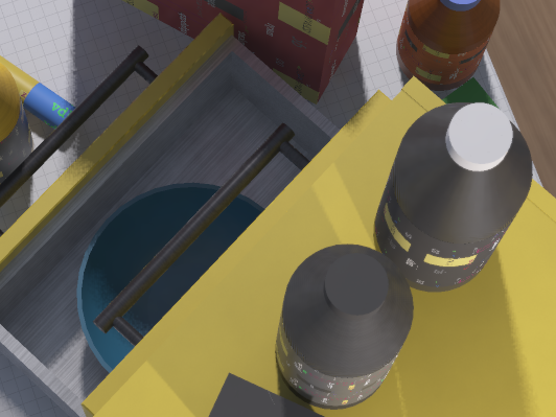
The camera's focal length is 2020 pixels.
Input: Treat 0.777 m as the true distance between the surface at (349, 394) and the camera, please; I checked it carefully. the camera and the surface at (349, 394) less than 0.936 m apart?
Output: Yes.
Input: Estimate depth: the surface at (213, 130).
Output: 1 m.
